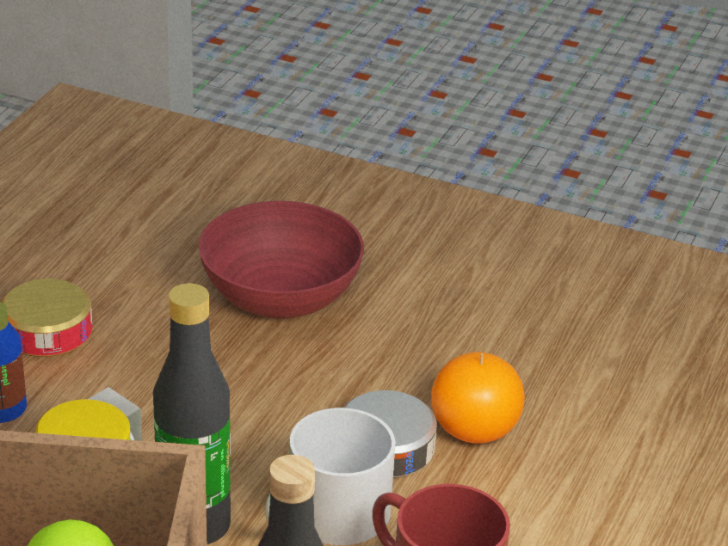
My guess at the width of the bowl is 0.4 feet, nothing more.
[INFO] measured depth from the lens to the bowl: 5.8 feet.
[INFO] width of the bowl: 0.5 feet.
